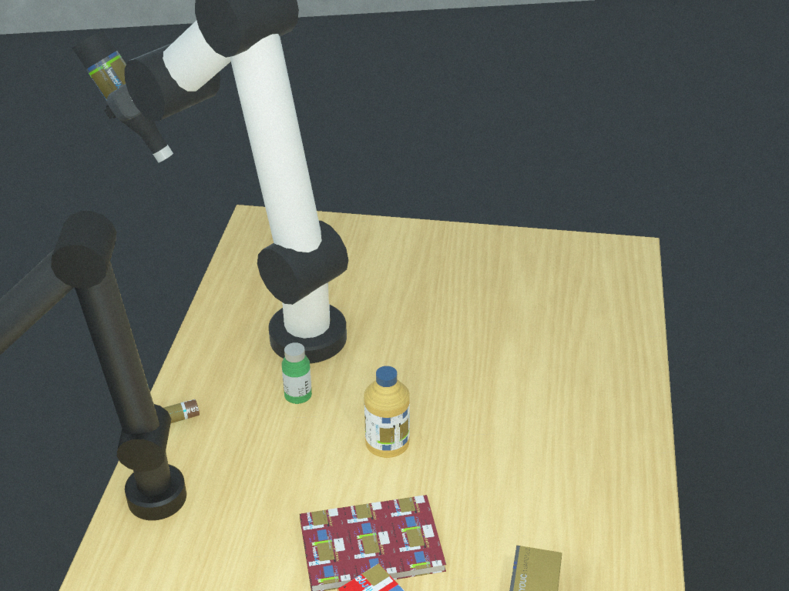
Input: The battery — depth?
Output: 1.64 metres
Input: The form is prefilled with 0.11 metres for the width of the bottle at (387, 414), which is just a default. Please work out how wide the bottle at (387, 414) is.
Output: 0.06 metres
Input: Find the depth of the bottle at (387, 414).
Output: 1.54 metres
